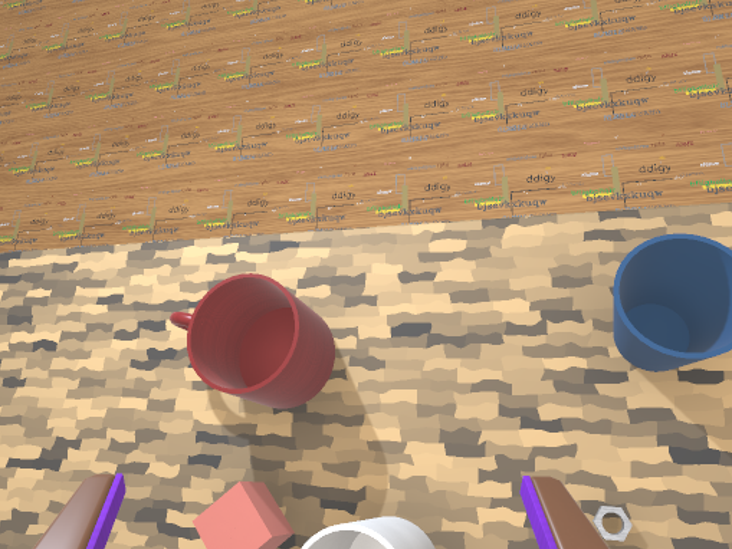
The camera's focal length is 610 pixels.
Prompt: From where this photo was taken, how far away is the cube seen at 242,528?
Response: around 42.1 cm

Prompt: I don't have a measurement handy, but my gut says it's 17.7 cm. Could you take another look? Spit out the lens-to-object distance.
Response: around 42.1 cm

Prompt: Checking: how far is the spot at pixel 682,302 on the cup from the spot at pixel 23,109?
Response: around 187.9 cm

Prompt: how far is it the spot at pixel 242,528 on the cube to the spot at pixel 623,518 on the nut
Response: around 24.8 cm

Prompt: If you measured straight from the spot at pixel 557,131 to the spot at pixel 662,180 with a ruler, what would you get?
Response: around 22.7 cm

